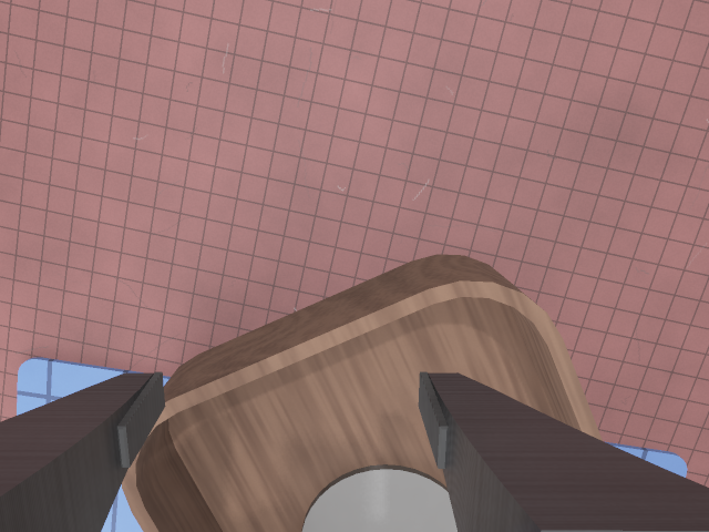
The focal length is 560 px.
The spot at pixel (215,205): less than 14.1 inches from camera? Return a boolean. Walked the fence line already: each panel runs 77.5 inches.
true
